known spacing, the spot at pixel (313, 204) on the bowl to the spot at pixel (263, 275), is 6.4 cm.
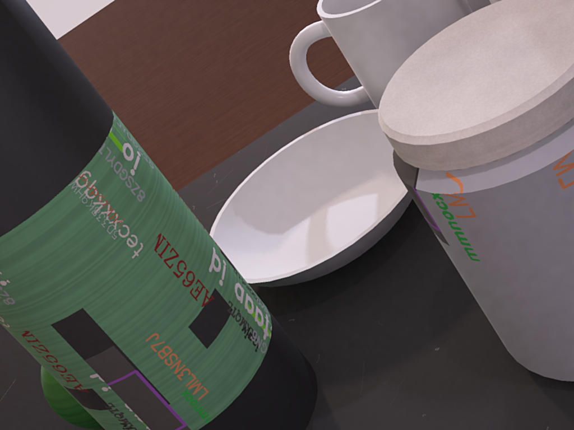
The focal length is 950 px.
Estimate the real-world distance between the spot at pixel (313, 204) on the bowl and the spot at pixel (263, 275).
6.4 cm

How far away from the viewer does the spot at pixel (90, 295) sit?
~35.1 cm

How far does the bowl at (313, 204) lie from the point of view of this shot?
~55.1 cm

